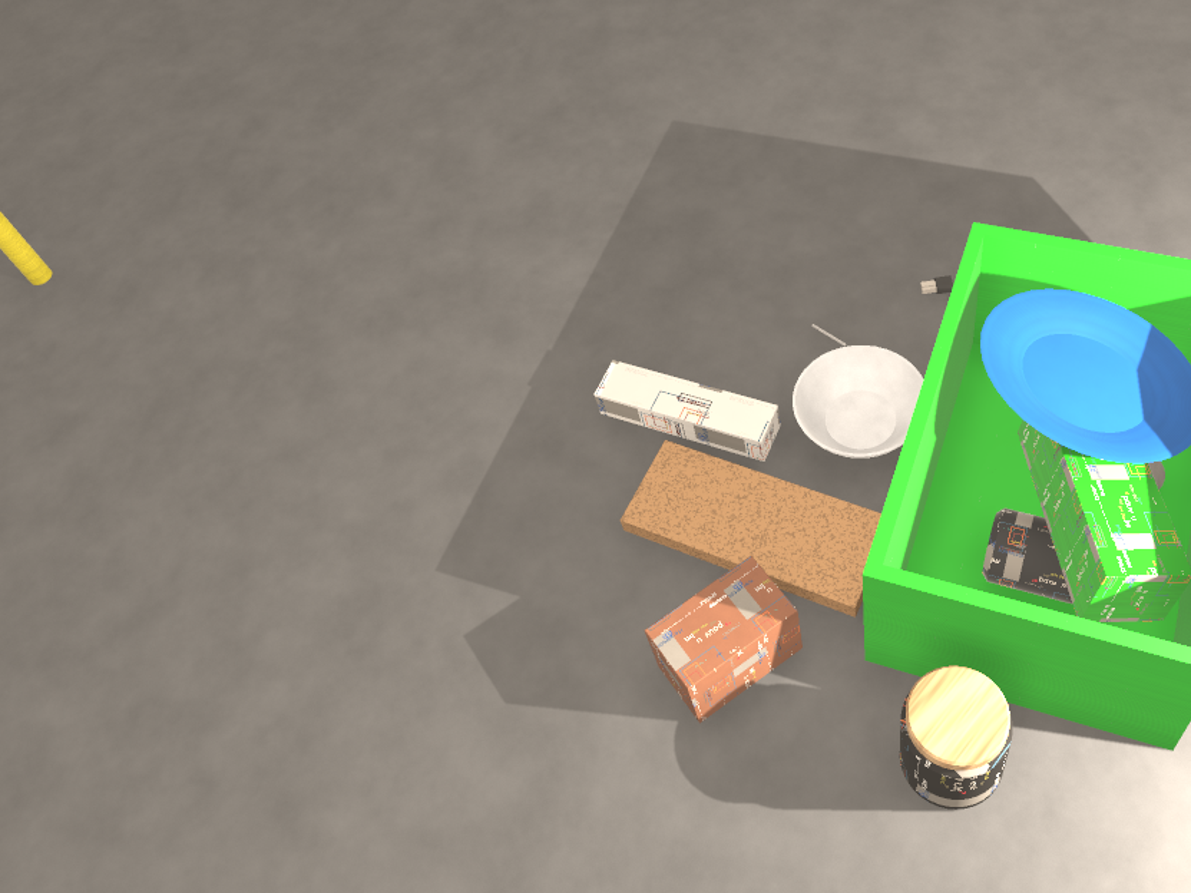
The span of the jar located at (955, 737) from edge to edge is 3 inches.
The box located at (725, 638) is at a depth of 39 inches.
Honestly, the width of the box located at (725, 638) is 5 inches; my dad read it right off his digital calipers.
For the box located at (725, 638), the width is 5 inches.
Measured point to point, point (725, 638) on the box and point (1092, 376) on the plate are 16 inches apart.
